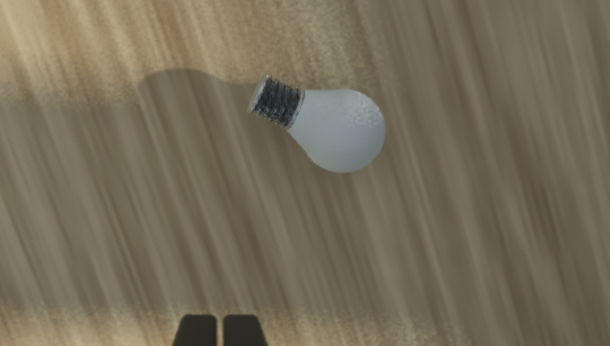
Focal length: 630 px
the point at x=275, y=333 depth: 9 inches.
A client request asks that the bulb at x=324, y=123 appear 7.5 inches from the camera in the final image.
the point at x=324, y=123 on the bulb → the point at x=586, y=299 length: 4.8 inches.
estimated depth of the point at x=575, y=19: 8.8 inches.
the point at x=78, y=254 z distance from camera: 8.3 inches.
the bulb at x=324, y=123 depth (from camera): 7.6 inches.
